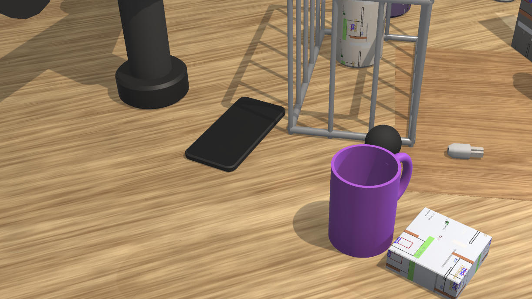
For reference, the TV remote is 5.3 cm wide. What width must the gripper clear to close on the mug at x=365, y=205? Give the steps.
Distance from the camera ≈ 63.6 cm
Edges: (329, 192), (396, 209)
Apparent size = √((396 − 329)² + (209 − 192)²) = 69 px
Focal length ≈ 670 px
Real size = distance from the camera × apparent size ÷ focal length = 63.6 × 69 ÷ 670 = 6.5 cm
